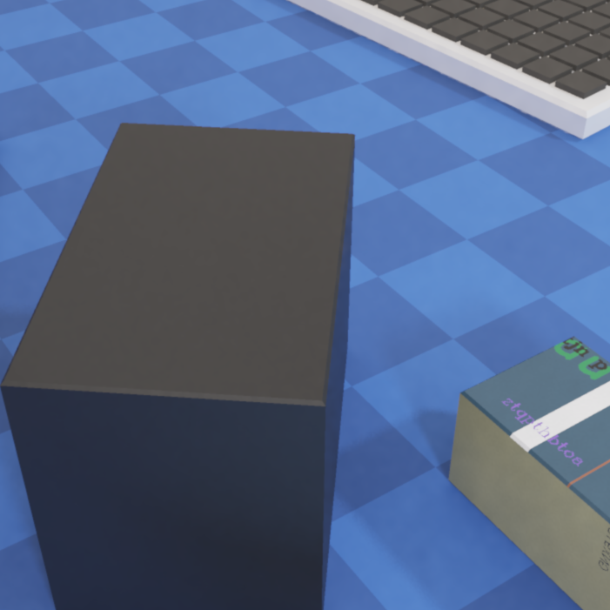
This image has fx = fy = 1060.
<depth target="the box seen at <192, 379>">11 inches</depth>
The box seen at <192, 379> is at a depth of 11 inches.
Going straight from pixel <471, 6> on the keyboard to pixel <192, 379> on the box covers 18 inches.
